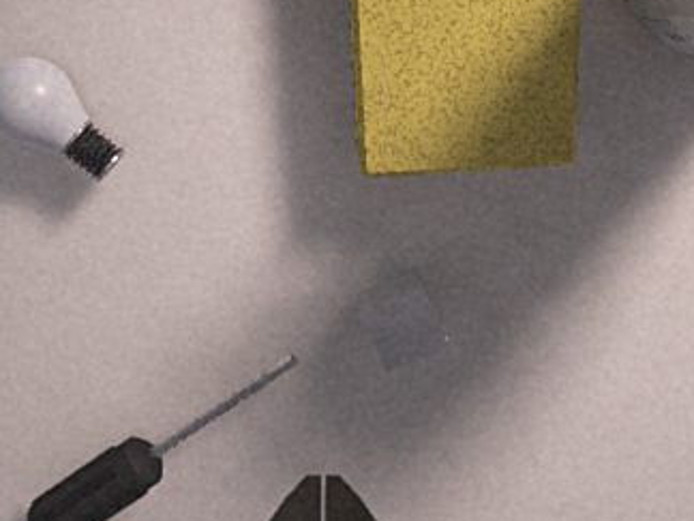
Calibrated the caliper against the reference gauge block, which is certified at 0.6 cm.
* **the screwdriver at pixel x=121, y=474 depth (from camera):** 29 cm.
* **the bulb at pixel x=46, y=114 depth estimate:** 24.7 cm.
